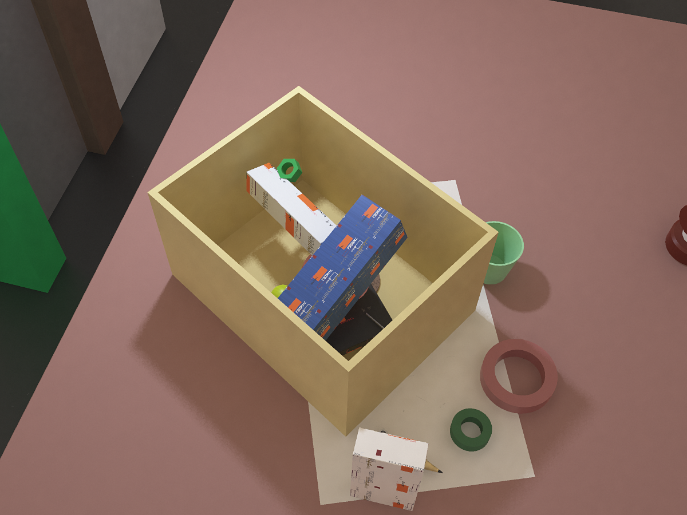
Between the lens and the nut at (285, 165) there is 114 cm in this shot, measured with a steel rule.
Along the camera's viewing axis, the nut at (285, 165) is 114 cm out.
